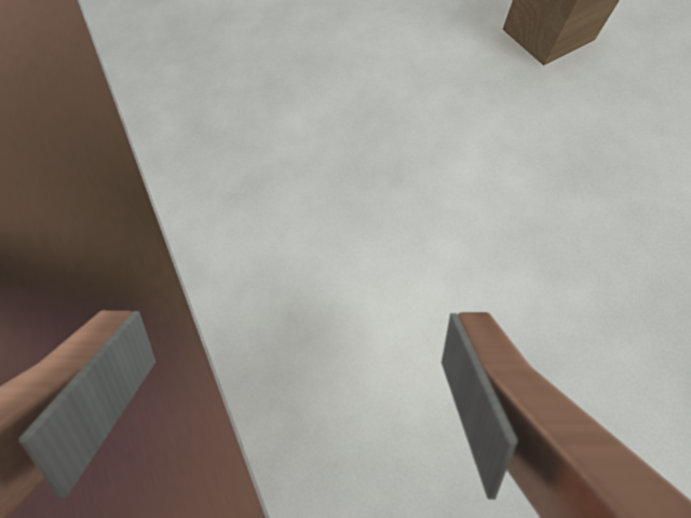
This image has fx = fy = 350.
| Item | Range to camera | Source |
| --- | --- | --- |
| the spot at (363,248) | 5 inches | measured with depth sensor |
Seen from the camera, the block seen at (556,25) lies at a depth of 5 inches.
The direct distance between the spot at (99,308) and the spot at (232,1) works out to 28 inches.
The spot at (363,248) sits 5 inches from the camera.
